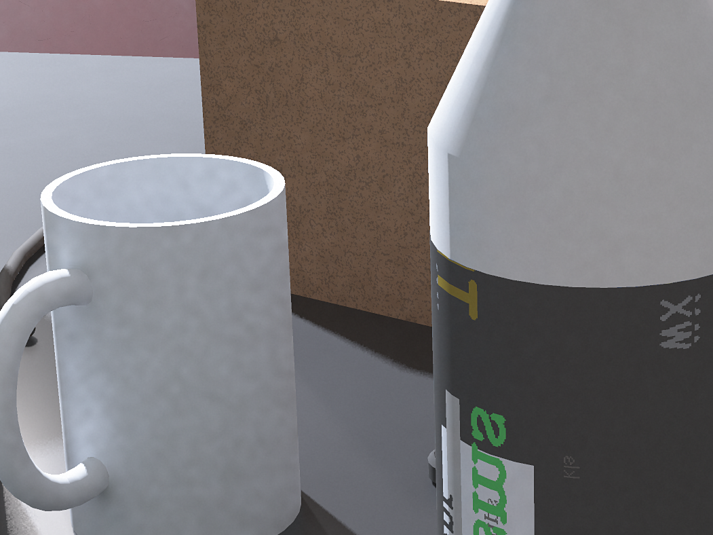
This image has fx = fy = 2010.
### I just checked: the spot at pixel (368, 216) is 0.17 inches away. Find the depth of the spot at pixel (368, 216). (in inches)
It looks closer to 28.6 inches, so I'd double-check that 0.17 inches.

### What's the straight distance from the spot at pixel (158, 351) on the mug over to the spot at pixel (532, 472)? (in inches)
6.7 inches

